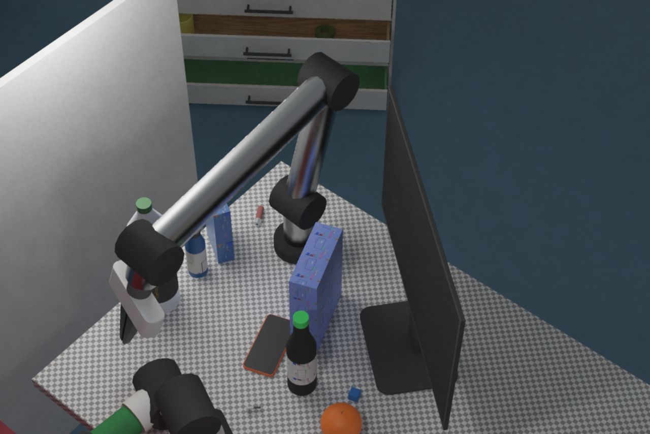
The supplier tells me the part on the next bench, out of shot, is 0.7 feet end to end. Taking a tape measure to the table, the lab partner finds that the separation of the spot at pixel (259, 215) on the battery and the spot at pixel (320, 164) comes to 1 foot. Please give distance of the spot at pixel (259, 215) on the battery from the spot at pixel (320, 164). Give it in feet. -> 1 foot
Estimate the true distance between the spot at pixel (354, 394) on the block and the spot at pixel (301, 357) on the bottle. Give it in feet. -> 0.5 feet
